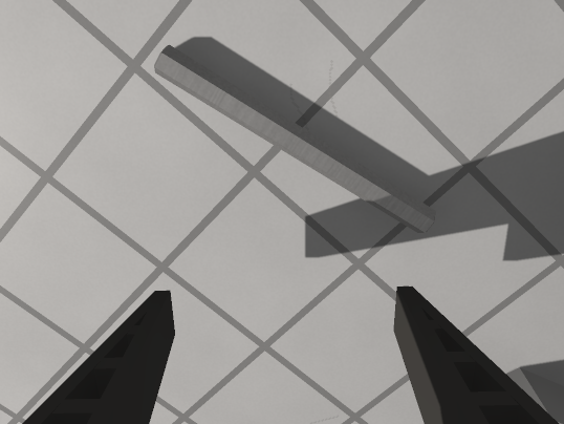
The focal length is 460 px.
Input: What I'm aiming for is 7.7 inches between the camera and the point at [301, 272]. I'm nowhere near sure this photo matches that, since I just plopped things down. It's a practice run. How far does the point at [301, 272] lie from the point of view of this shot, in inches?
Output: Approximately 5.4 inches.
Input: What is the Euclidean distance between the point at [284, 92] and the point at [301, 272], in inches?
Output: Approximately 2.1 inches.
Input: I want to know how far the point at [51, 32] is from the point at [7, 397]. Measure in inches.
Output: Approximately 4.8 inches.
